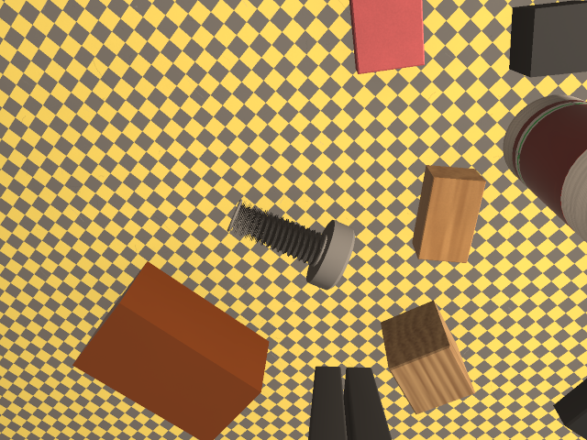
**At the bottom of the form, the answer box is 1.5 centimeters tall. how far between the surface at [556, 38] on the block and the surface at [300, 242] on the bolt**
About 15.5 centimeters

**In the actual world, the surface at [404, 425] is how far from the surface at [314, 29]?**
About 27.1 centimeters

